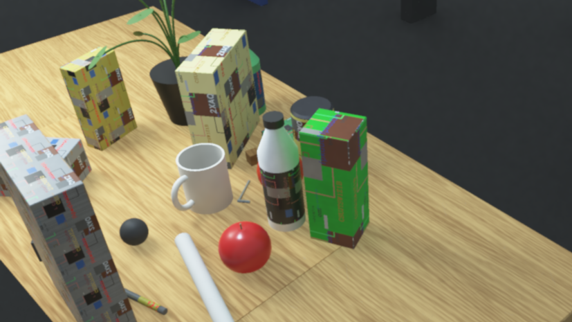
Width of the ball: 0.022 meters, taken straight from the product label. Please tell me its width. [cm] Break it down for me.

True span = 2.2 cm (from the question)
There's nothing to calculate: the width is 2.2 cm.
